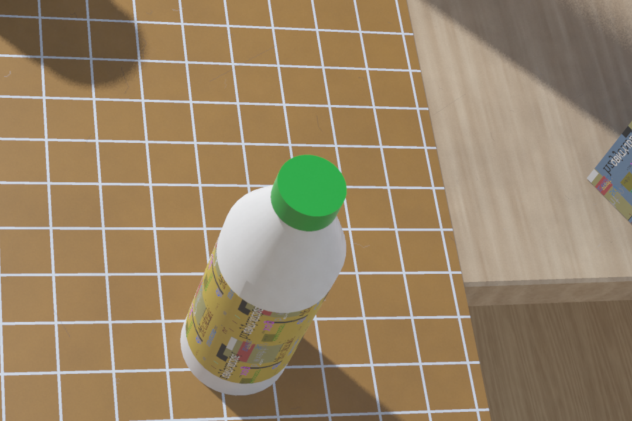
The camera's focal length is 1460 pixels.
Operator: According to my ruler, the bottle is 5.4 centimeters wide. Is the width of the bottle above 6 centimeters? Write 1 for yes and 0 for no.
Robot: 0
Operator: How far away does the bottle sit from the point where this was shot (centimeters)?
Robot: 62.4 centimeters
